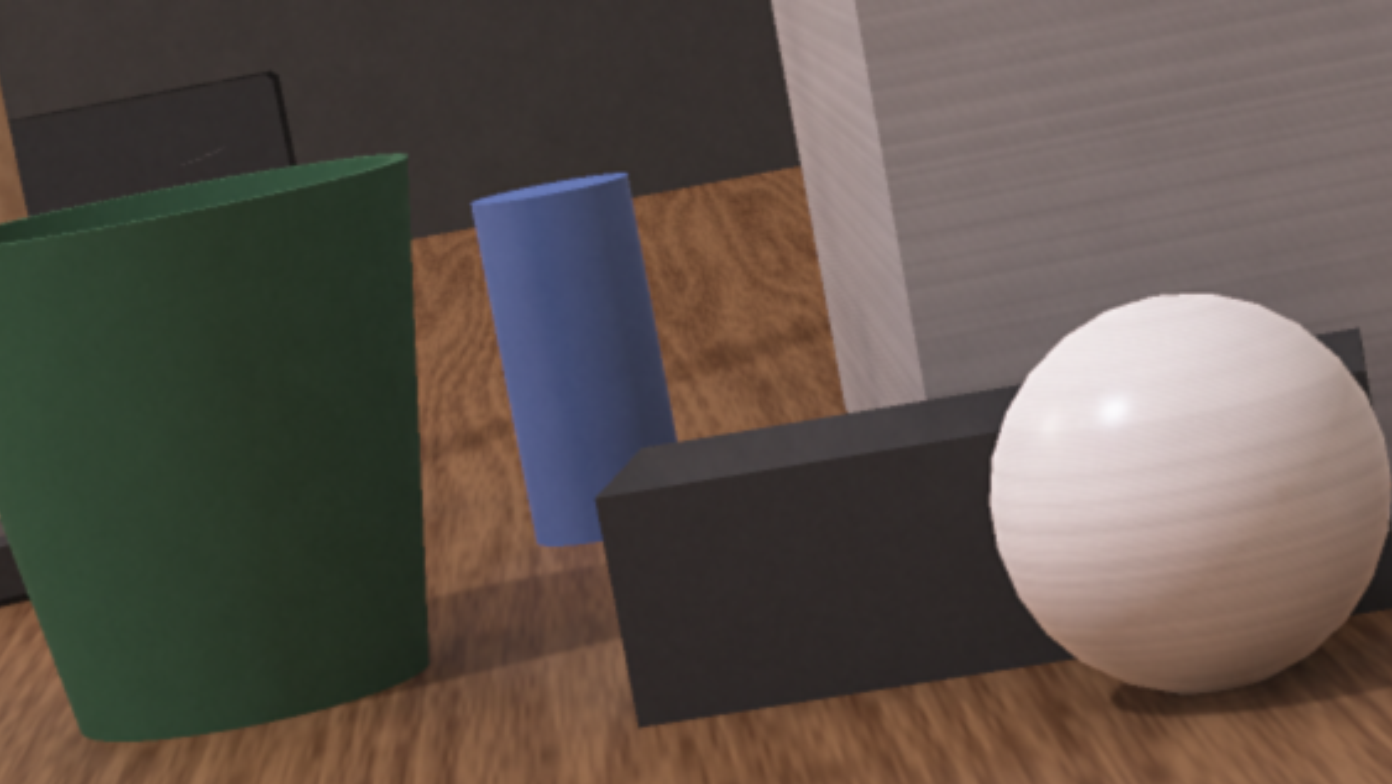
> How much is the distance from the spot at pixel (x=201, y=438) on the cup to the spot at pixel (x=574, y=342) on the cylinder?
159 mm
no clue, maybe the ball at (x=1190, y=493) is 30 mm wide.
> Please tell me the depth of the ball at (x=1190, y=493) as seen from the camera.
625 mm
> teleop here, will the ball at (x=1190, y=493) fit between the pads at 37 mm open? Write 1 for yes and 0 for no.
0
